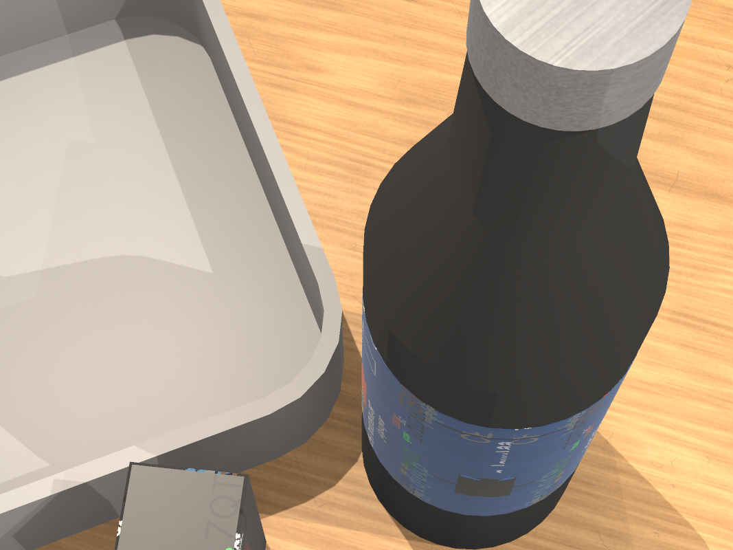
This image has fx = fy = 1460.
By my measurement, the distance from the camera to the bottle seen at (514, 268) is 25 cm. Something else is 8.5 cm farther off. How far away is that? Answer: 33.5 cm
